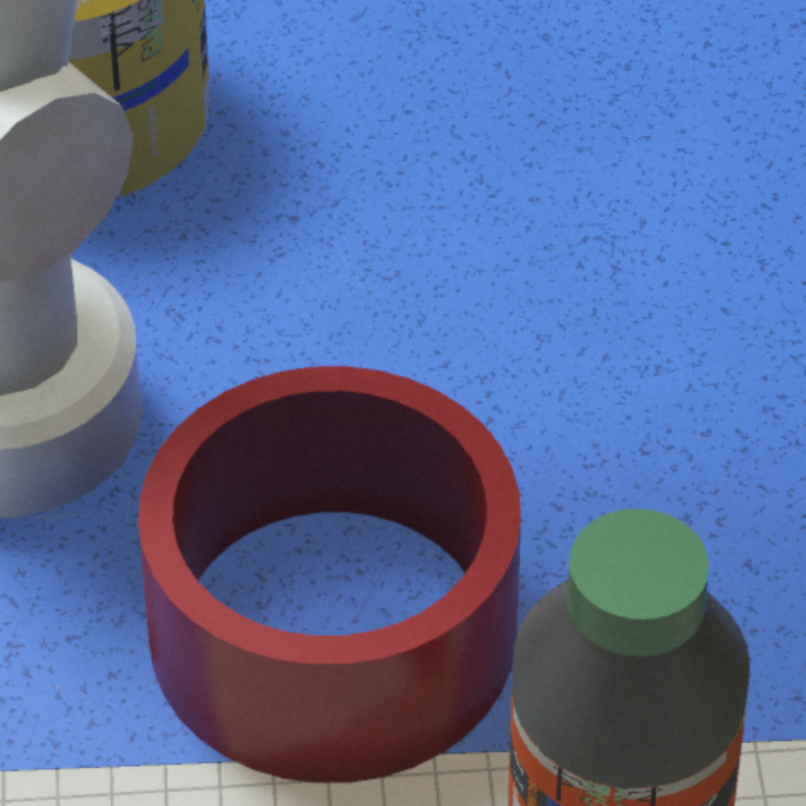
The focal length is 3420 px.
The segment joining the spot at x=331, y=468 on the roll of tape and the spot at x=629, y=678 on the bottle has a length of 16 cm.
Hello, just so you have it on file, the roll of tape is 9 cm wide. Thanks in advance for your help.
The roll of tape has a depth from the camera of 88 cm.
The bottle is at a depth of 74 cm.
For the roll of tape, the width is 9 cm.
